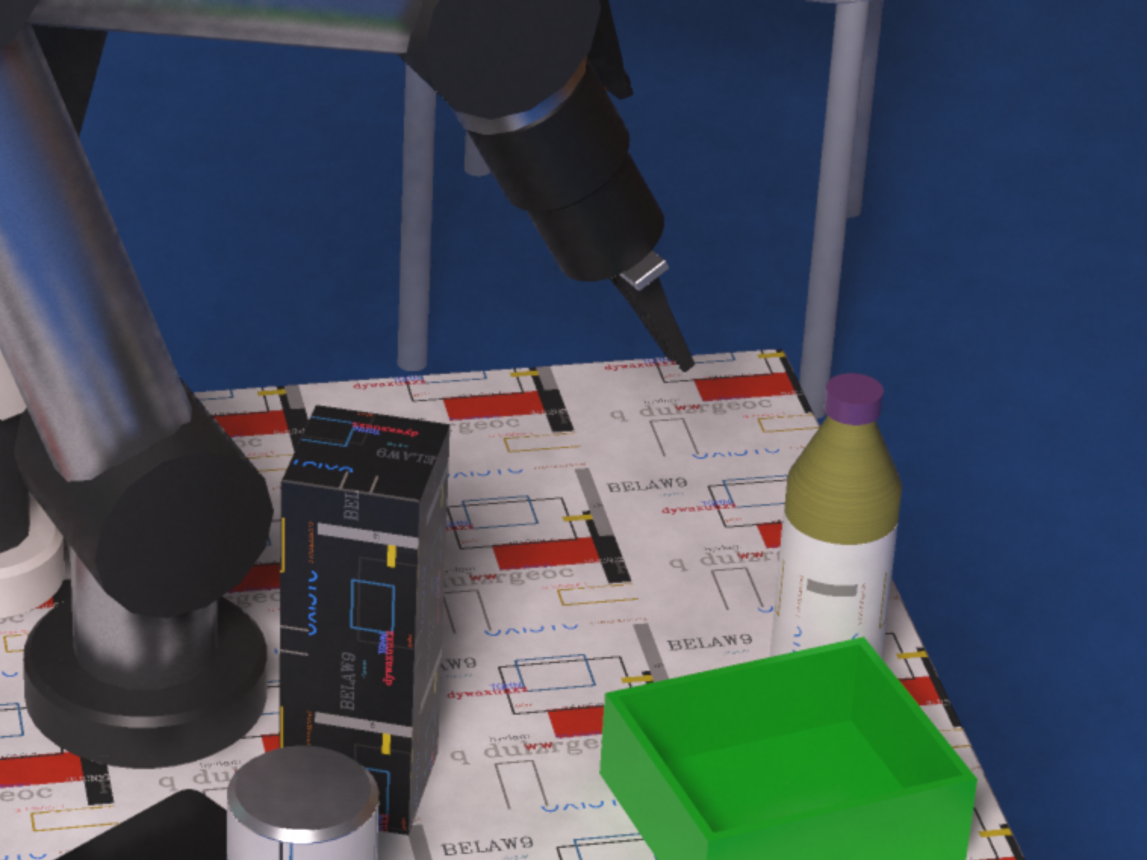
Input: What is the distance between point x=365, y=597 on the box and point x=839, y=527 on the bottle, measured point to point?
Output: 0.27 m
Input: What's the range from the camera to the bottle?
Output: 2.05 m
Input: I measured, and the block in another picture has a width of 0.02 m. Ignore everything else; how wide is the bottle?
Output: 0.06 m
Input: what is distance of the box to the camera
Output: 1.95 m
